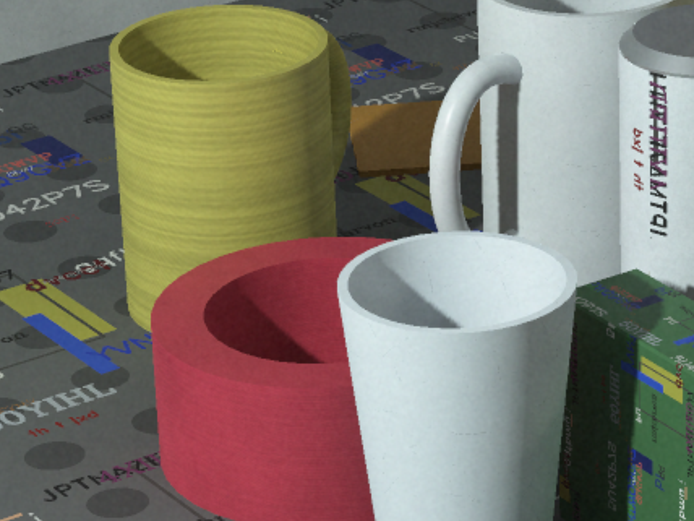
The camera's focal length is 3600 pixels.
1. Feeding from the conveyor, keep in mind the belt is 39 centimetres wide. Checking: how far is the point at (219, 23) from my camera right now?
122.7 centimetres.
